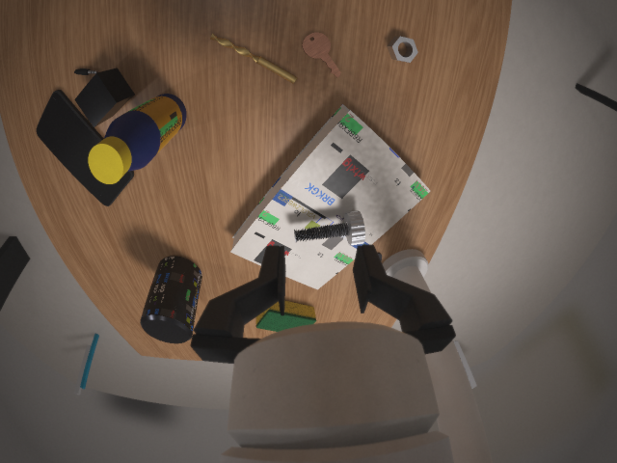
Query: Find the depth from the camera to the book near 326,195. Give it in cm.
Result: 27.7 cm
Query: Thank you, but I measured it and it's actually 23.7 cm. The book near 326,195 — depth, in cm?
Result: 23.7 cm
